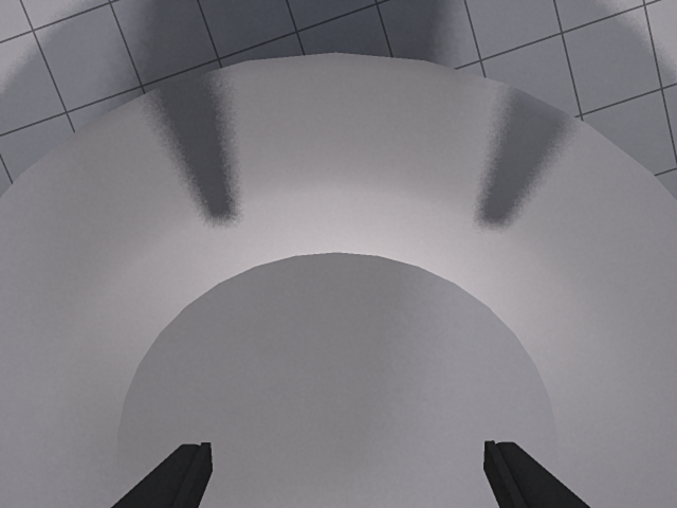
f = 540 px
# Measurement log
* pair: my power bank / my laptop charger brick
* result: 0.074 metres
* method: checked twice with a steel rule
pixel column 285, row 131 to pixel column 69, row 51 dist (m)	0.06
